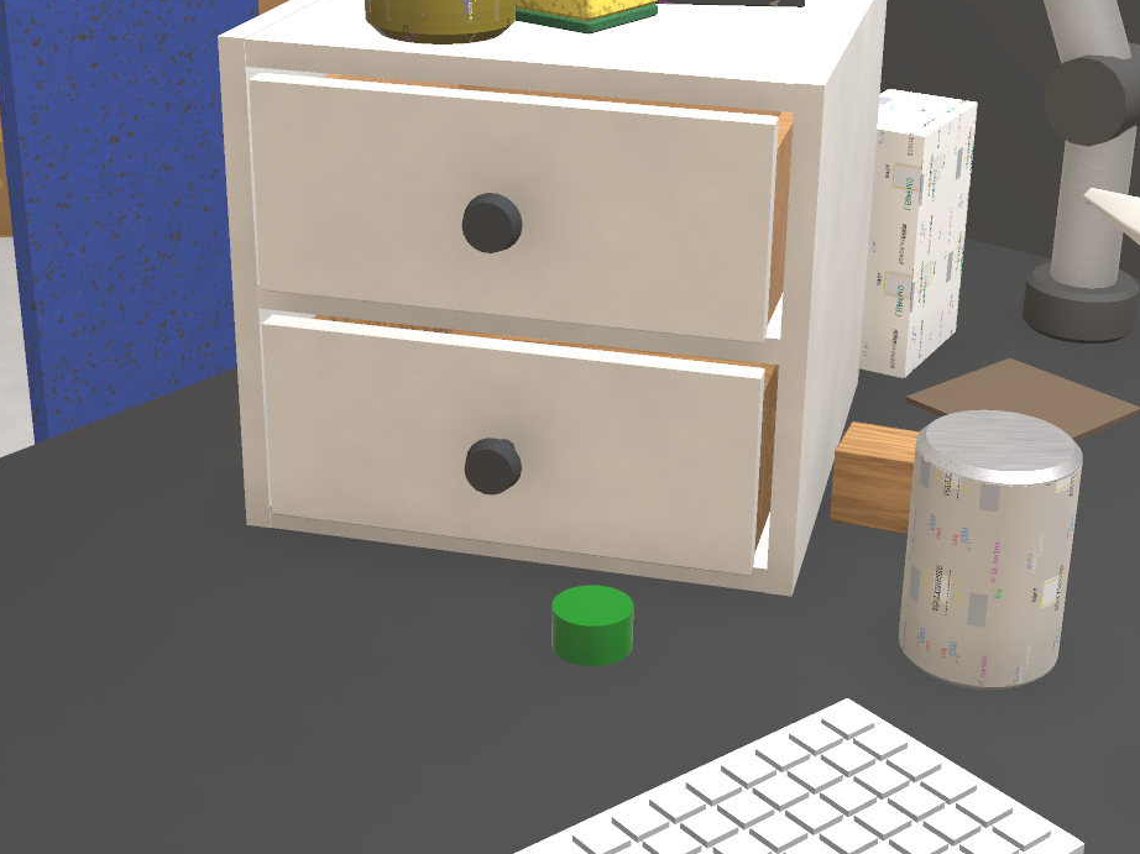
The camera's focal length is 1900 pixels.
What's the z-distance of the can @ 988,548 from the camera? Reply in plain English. 82.9 cm, roughly.
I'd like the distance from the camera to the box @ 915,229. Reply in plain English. 115.9 cm from the camera.
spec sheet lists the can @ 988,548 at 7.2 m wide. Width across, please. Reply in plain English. Roughly 7.2 cm. The 7.2 m figure must have the wrong number or unit.
